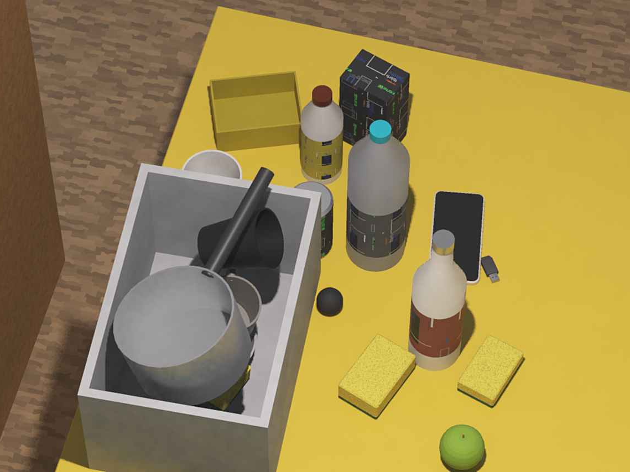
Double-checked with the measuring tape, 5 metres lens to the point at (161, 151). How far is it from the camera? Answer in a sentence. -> It's 5 metres, as stated.
